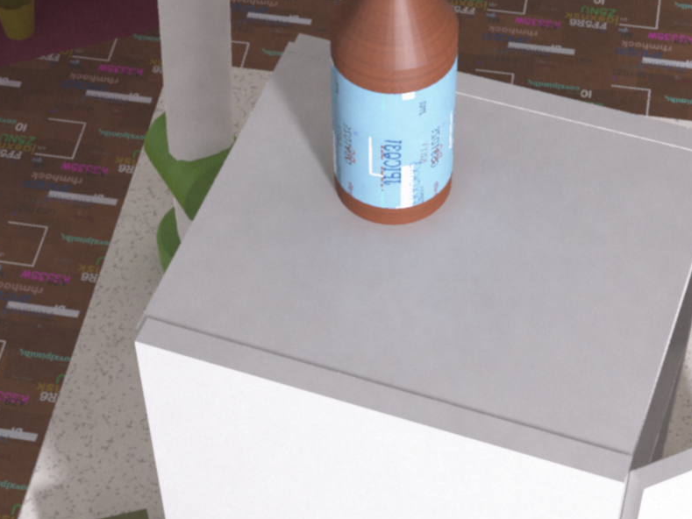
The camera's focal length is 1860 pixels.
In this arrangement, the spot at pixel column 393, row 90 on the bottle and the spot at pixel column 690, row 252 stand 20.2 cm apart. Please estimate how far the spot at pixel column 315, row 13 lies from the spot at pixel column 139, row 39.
about 32 cm
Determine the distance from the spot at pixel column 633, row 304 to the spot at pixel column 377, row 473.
about 17 cm
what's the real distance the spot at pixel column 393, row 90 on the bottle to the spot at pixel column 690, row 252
20.2 cm
